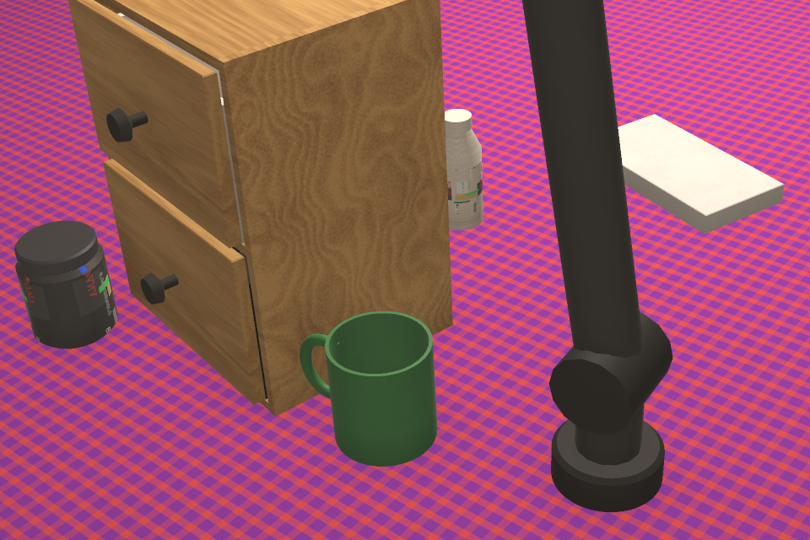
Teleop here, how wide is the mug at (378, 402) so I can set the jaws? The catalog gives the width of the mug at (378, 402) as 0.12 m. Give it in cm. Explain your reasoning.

Real size = 12.0 cm (from the question)
Answer: 12.0 cm
